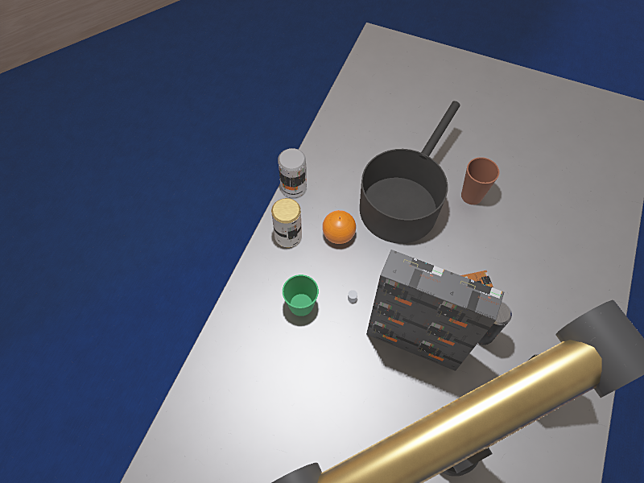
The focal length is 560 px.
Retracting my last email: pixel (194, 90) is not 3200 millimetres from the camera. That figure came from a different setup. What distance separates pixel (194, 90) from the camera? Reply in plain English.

The depth of pixel (194, 90) is 2799 millimetres.

